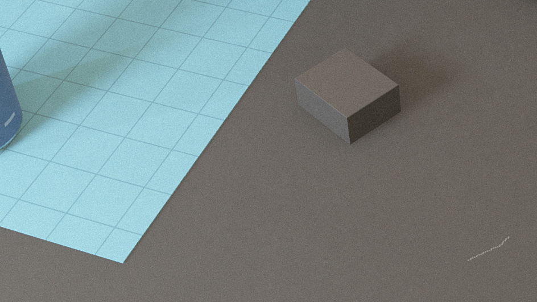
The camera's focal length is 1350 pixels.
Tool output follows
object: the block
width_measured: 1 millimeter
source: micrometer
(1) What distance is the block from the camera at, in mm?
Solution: 687 millimeters.
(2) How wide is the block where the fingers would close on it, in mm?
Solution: Roughly 48 millimeters. The 1 millimeter figure must have the wrong number or unit.
